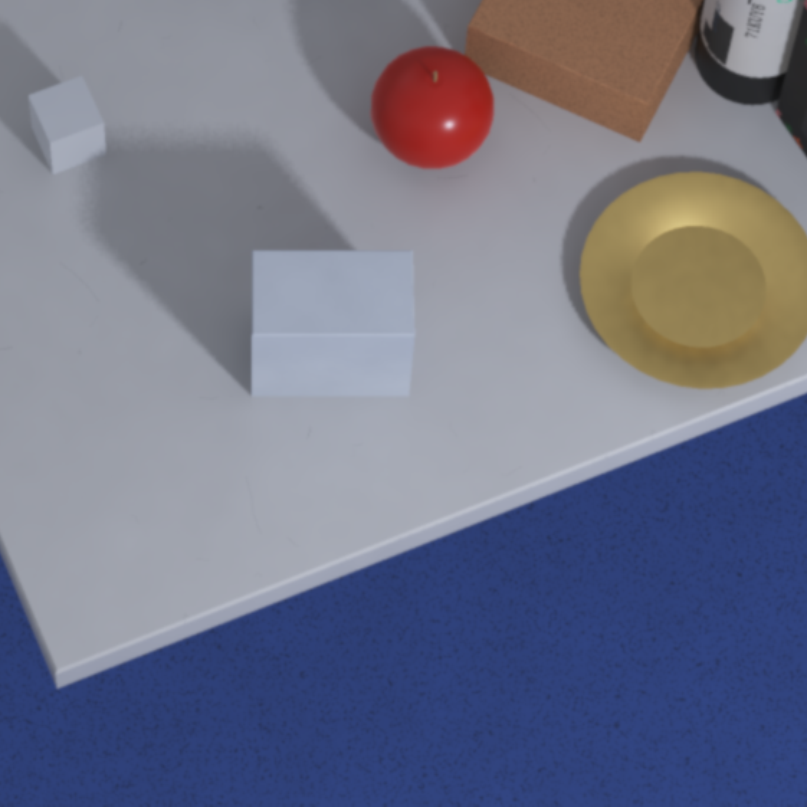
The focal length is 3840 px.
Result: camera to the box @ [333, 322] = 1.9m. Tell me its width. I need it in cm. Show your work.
Depth = 190.0 cm (from the question)
Opposite edges: (252, 322), (413, 322)
Size in pixels = 413 - 252 = 161 px
Actual size = depth * size in pixels / focal length = 190.0 * 161 / 3840 = 8.0 cm
